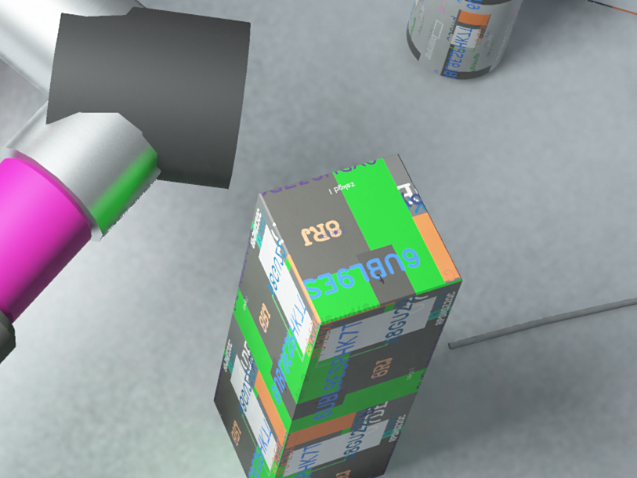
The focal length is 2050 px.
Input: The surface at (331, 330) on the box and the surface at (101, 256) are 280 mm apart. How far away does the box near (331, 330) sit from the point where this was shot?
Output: 939 mm
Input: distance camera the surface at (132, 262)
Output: 1185 mm
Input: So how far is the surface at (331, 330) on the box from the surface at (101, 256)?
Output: 280 mm
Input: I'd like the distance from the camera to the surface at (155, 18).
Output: 972 mm
